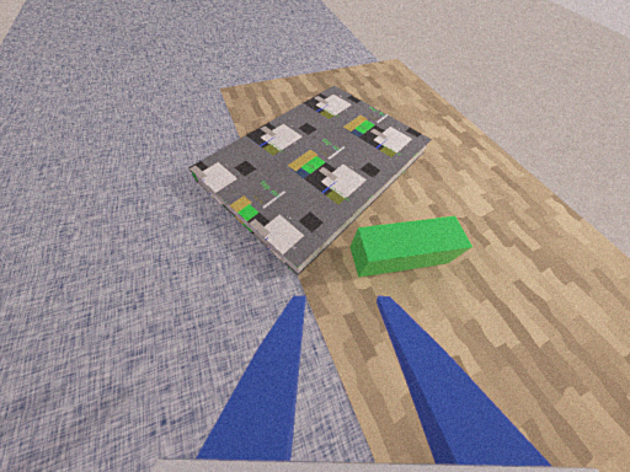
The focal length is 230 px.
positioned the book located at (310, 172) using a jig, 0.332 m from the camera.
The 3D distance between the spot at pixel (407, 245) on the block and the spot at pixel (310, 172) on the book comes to 0.169 m.
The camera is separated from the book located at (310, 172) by 0.332 m.
